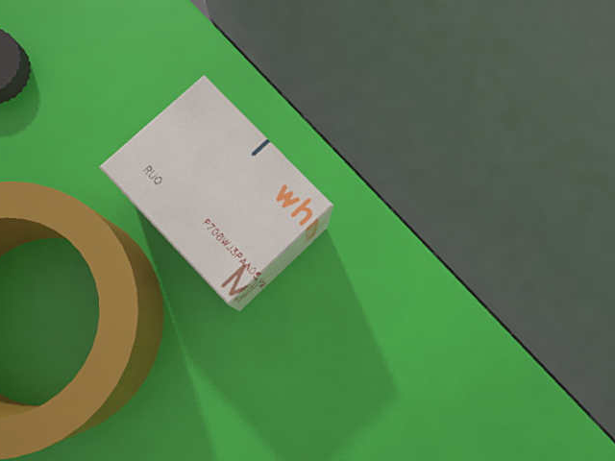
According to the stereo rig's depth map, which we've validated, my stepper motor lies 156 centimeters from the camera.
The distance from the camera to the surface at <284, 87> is 126 centimeters.
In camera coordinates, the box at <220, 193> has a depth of 24 centimeters.
